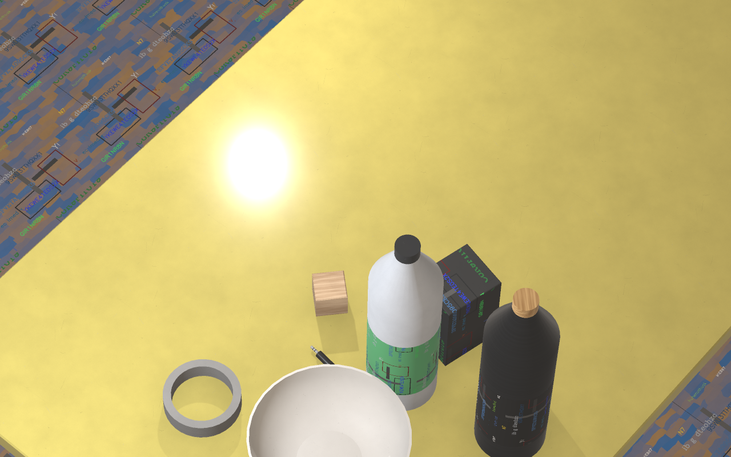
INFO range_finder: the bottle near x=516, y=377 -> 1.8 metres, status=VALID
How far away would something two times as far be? 3.6 metres
